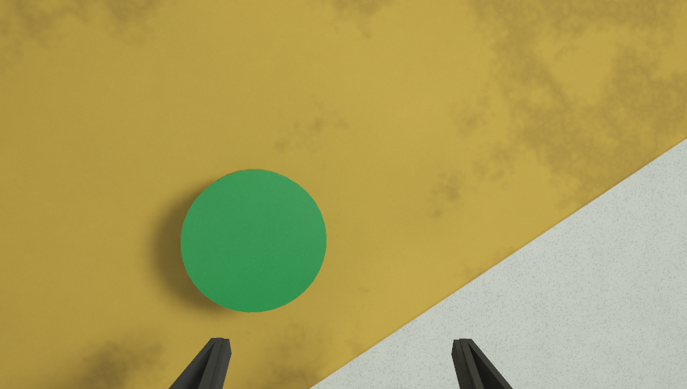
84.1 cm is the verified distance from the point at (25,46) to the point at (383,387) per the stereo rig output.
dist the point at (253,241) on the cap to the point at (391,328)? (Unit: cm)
6.8cm

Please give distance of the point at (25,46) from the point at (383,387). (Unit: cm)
84.1cm

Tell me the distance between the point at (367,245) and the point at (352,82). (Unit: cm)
6cm

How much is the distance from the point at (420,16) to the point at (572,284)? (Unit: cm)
89.6cm

